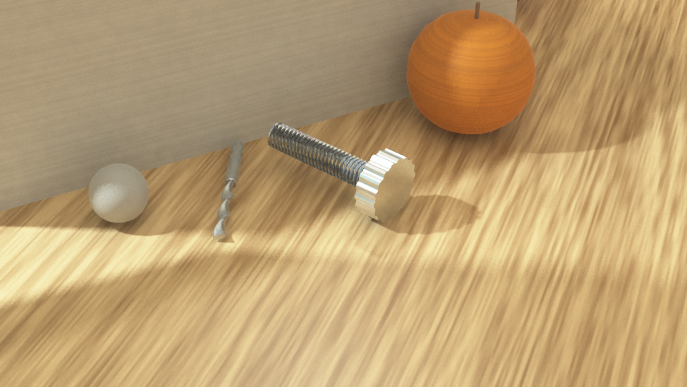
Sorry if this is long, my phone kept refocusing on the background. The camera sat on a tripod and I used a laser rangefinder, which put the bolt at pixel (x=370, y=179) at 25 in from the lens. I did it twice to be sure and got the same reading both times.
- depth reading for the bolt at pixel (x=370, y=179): 25 in
